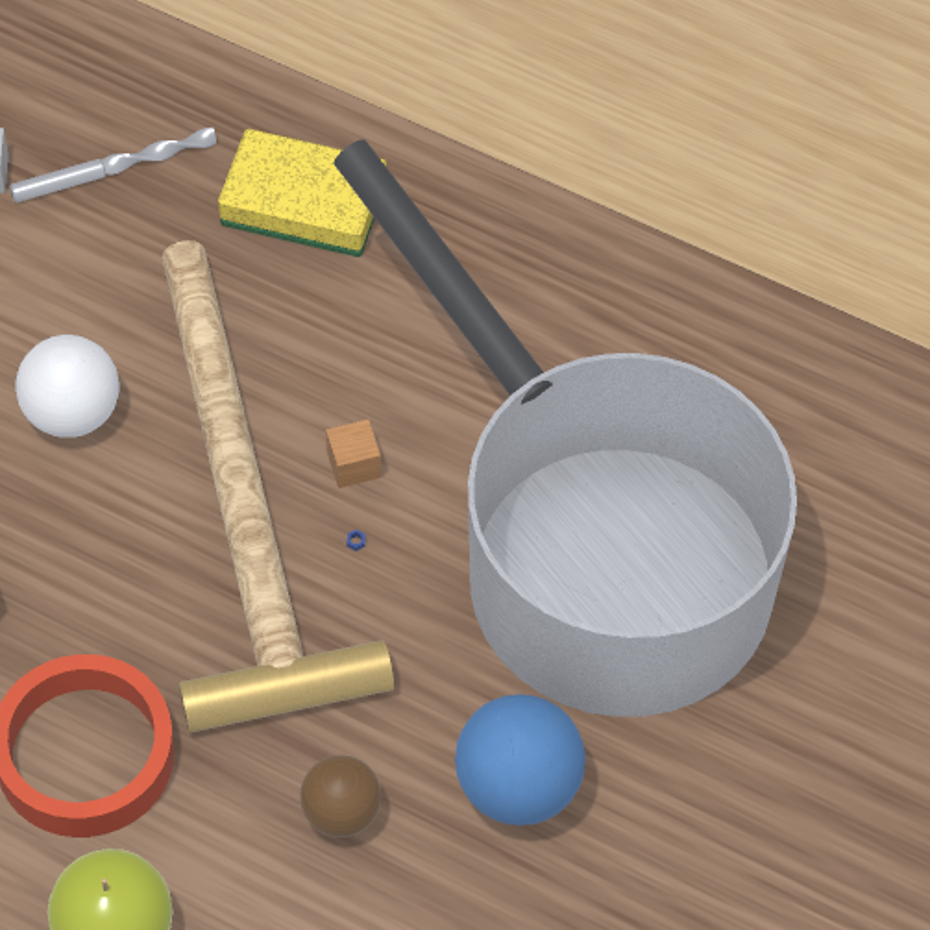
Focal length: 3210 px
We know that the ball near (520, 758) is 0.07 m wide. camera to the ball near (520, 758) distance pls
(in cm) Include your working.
Real size = 7.0 cm (your figure)
Edges: (455, 759), (585, 759)
Size in the image = 585 - 455 = 130 px
Depth = focal length * real size / size in the image = 3210 * 7.0 / 130 = 172.8 cm
